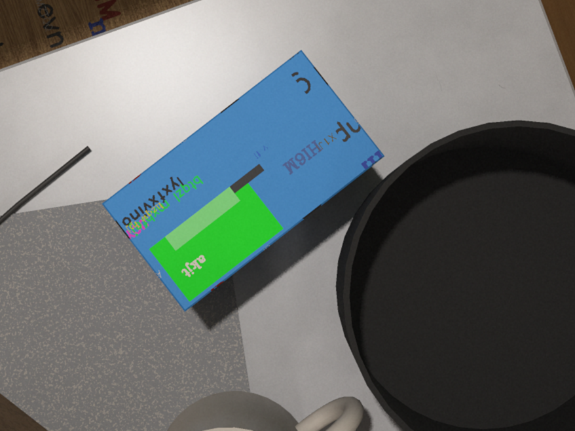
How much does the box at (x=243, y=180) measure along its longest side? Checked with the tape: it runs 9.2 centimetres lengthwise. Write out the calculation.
True size ~ 9.2 cm (from the question)
No estimate is needed, so the answer is 9.2 cm.
